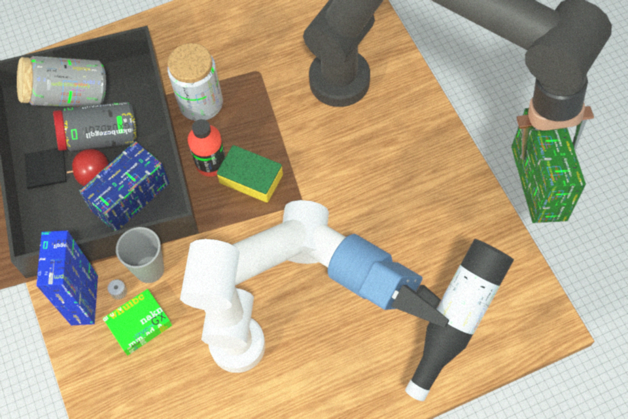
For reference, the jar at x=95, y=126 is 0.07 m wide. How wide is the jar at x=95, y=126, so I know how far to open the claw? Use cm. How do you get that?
Real size = 7.0 cm (your figure)
There's nothing to calculate: the width is 7.0 cm.
